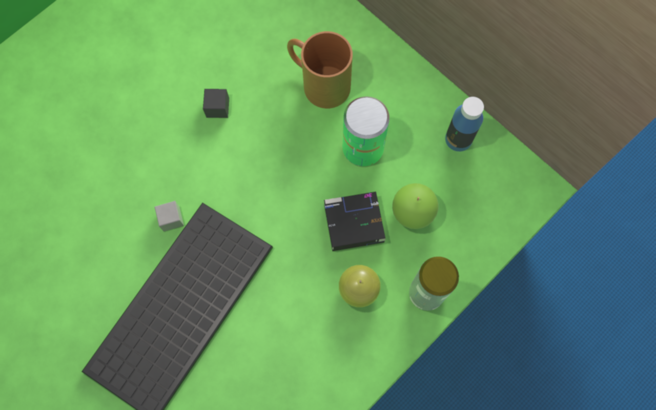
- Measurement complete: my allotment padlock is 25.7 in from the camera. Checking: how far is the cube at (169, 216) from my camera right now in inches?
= 41.8
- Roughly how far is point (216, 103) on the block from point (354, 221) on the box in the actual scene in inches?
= 11.4
